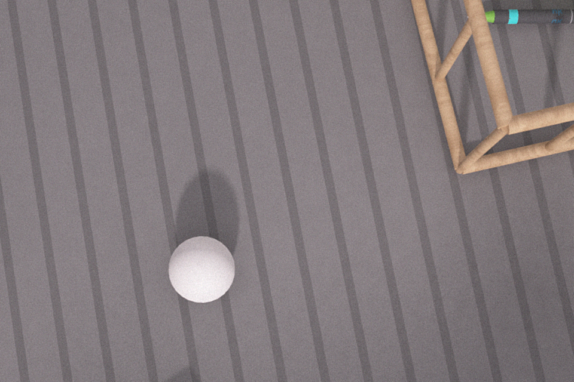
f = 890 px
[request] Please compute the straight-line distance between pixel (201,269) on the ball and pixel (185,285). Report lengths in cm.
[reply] 1.2
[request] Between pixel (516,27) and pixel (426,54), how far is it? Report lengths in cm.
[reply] 5.7
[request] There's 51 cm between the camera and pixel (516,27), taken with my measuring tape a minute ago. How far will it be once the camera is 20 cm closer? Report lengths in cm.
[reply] 31
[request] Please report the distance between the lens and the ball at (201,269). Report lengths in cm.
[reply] 45.5
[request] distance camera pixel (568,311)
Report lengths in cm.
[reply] 48.6
